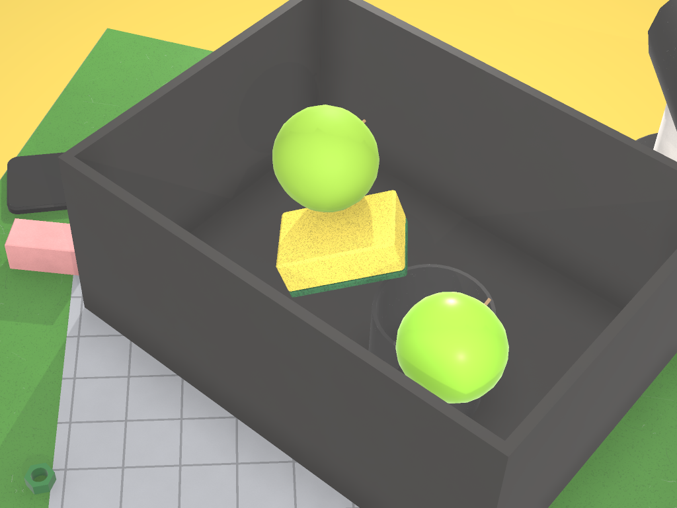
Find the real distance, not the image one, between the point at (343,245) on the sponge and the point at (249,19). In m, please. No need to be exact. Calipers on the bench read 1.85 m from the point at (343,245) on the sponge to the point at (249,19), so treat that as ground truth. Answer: 1.85 m
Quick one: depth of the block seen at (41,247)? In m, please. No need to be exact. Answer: around 1.3 m
